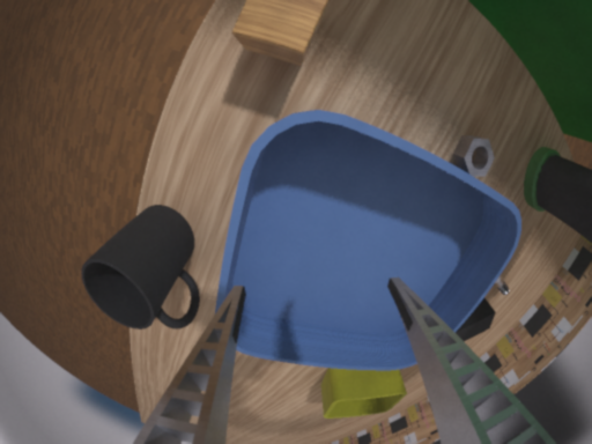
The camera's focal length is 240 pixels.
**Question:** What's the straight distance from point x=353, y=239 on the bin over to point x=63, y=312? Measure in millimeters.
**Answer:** 2539 mm

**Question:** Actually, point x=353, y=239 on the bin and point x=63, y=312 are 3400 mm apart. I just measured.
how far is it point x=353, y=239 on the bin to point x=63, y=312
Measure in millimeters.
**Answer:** 3400 mm

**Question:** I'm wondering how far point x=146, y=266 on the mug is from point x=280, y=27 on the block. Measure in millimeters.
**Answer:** 258 mm

